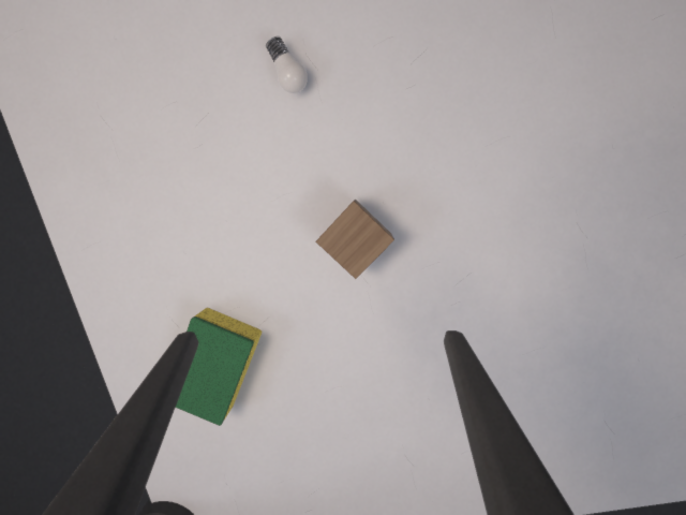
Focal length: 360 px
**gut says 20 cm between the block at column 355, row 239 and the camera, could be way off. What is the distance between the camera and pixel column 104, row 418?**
139.7 cm.

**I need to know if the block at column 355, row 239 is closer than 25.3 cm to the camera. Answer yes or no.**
No.

